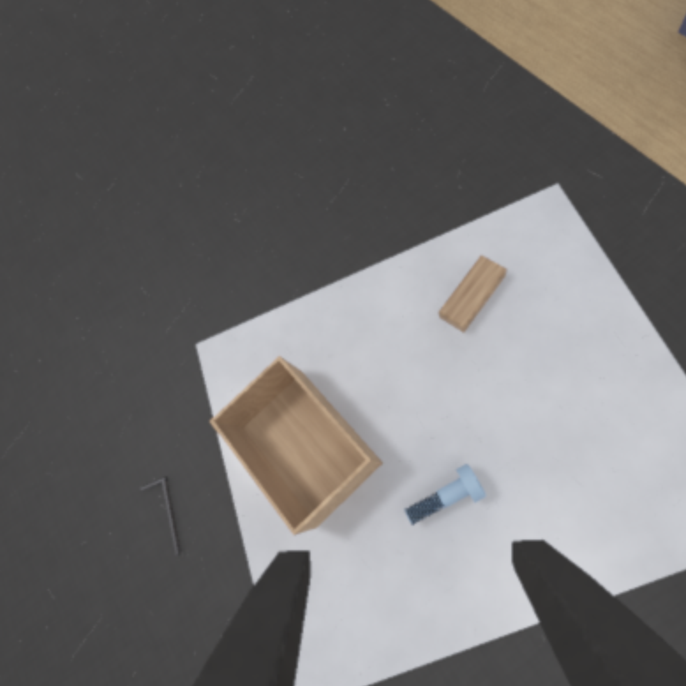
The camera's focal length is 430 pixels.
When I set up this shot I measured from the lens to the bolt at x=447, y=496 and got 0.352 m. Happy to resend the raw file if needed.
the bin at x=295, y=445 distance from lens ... 0.42 m.
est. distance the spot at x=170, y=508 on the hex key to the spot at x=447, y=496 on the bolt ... 0.269 m.
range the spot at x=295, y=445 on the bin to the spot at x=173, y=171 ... 0.394 m.
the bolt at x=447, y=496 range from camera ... 0.352 m.
